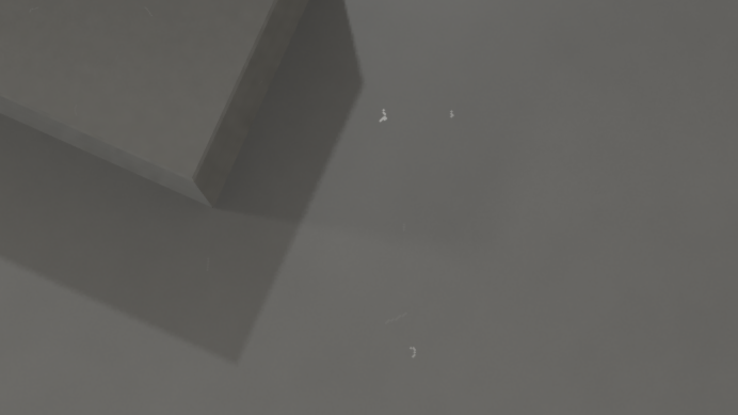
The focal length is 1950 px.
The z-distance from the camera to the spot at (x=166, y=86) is 49.7 cm.
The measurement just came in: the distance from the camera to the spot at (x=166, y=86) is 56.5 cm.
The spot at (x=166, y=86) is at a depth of 56.5 cm.
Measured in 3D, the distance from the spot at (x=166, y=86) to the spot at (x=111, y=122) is 1.9 cm.
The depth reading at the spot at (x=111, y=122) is 56.4 cm.
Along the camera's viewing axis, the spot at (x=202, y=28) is 56.7 cm out.
